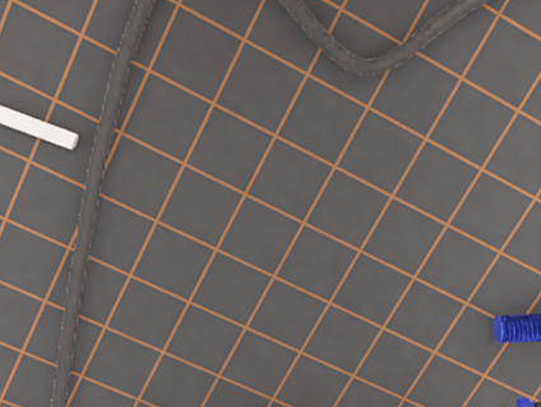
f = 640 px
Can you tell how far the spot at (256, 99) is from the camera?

0.204 m

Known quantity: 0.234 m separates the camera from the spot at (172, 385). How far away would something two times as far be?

0.468 m

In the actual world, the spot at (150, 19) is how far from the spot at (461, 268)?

0.131 m

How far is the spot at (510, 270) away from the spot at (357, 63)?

0.091 m

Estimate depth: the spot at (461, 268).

0.219 m

